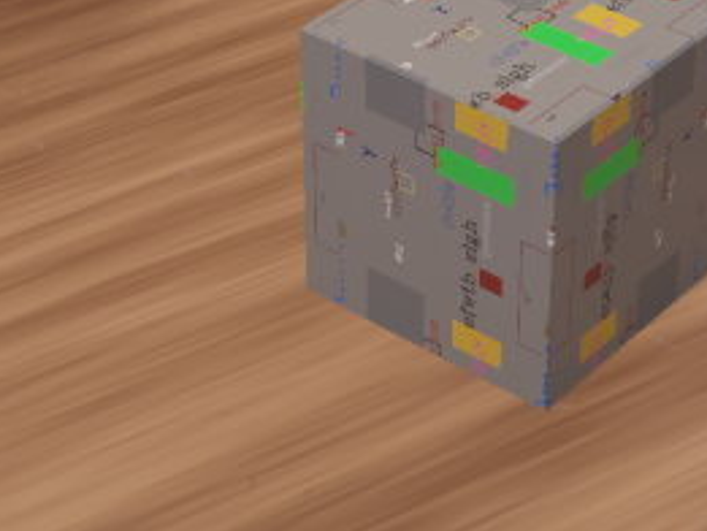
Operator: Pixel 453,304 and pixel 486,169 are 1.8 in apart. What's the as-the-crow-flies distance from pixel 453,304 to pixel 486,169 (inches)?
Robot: According to the information above, 1.8 in.
